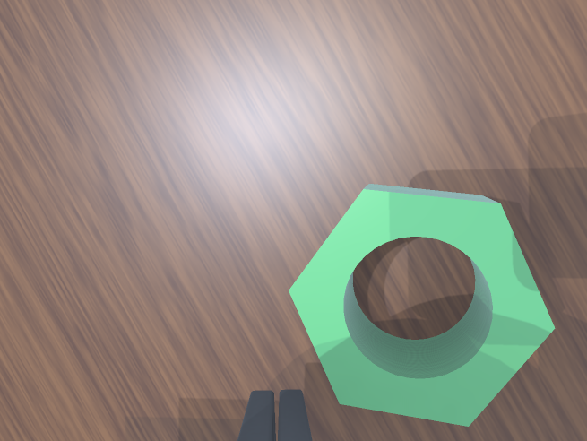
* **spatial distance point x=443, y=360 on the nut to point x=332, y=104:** 0.054 m
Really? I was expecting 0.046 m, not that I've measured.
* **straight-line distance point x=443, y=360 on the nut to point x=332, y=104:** 0.054 m
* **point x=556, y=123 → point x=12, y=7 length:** 0.119 m
